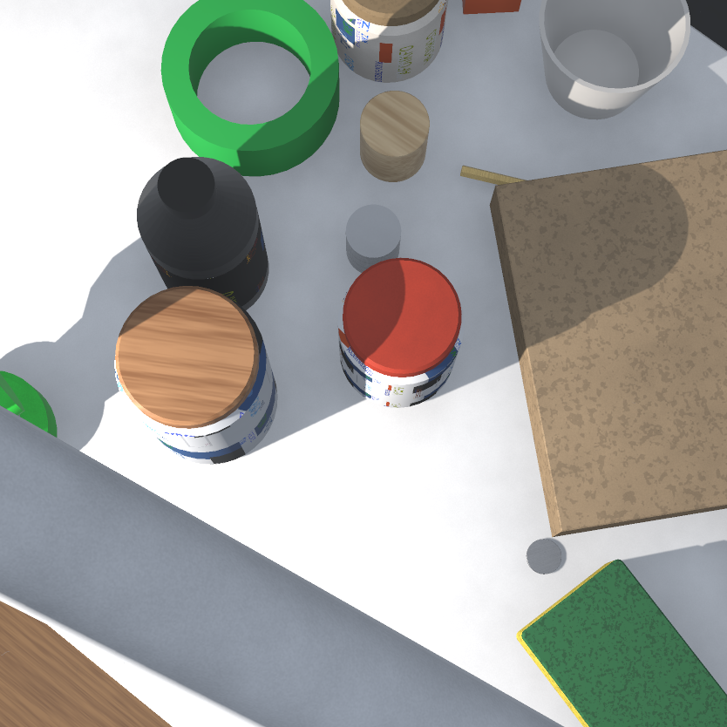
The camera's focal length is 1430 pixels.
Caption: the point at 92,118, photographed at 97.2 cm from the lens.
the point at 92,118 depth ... 97.2 cm
